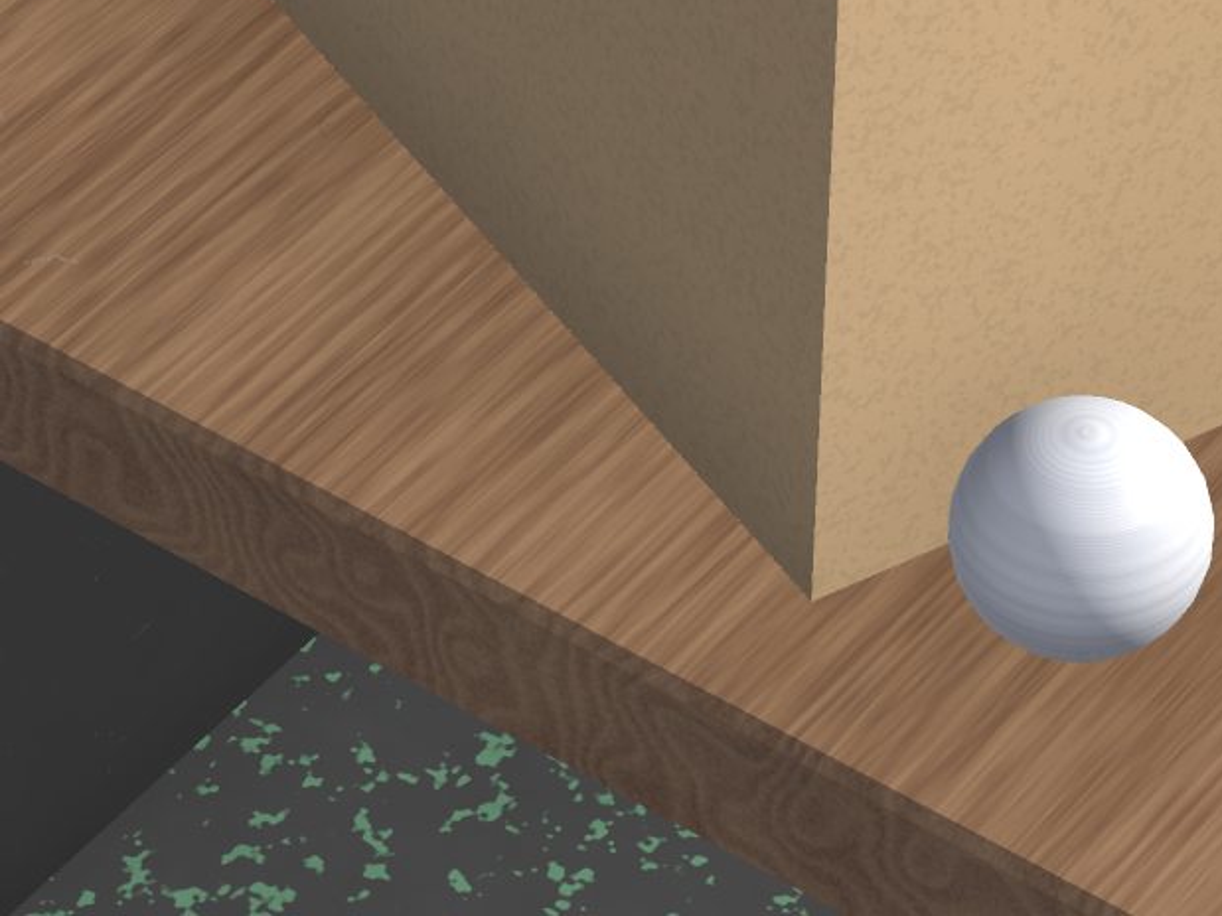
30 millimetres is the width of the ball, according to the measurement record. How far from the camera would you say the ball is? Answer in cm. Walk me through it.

Actual span ≈ 3.0 cm, as given
Opposite edges: (987, 435), (1173, 621)
Apparent span = √((1173 − 987)² + (621 − 435)²) = 263 px
Focal length ≈ 6160 px
Depth = focal length × actual span ÷ apparent span = 6160 × 3.0 ÷ 263 = 70.3 cm
